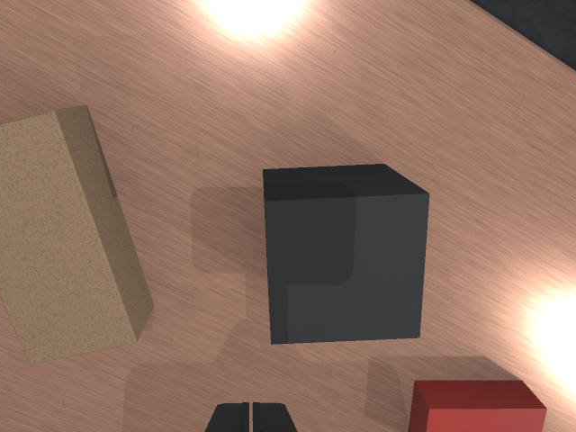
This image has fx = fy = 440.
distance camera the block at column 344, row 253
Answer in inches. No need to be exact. About 7 in
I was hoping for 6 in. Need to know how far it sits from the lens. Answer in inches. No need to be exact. About 7 in
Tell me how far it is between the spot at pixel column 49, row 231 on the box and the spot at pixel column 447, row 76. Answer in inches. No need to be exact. About 8 in
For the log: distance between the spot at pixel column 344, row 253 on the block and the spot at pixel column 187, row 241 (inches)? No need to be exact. About 4 in
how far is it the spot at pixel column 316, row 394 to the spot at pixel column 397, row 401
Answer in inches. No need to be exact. About 2 in
